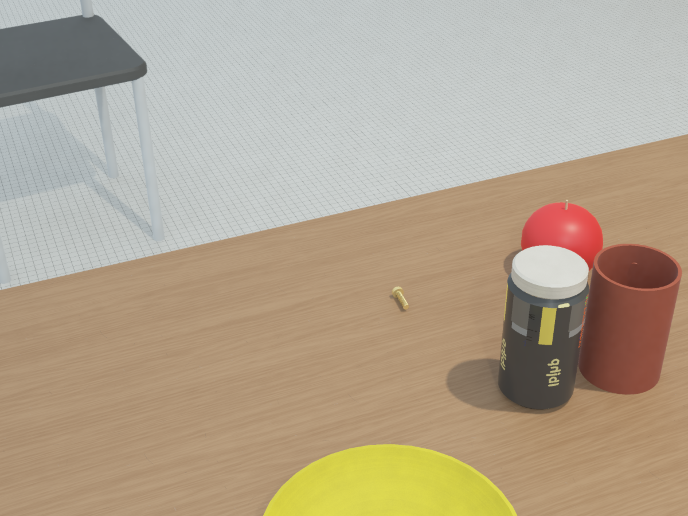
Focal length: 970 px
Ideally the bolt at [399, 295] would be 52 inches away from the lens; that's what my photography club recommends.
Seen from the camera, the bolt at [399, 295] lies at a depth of 38 inches.
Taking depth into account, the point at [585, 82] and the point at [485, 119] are 18 inches apart.
